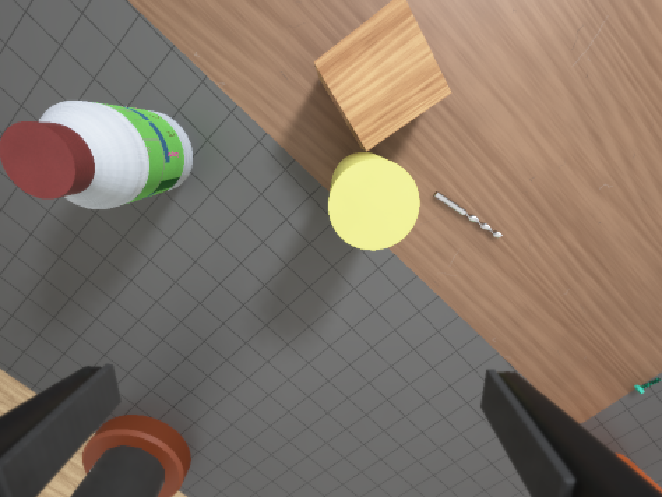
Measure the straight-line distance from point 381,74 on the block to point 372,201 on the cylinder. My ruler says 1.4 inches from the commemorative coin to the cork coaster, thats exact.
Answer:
Roughly 2.6 inches.
